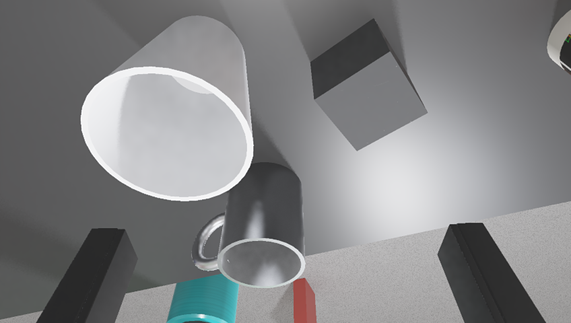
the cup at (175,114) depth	10 in.
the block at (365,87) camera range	8 in.
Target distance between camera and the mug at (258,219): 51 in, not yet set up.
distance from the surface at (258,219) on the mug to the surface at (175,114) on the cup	4 in.
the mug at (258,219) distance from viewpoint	10 in.
